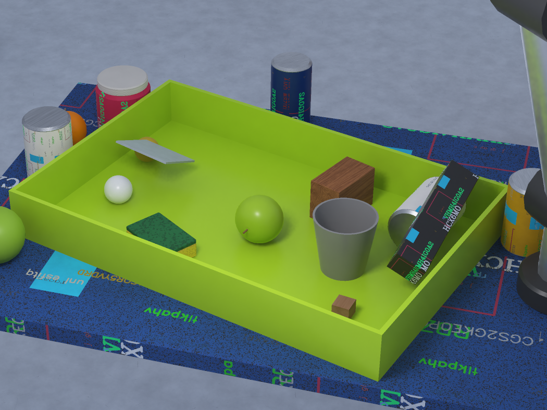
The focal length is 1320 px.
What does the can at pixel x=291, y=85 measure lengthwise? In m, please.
about 0.1m

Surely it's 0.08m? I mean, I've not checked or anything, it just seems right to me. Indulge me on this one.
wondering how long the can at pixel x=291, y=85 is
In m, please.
about 0.1m

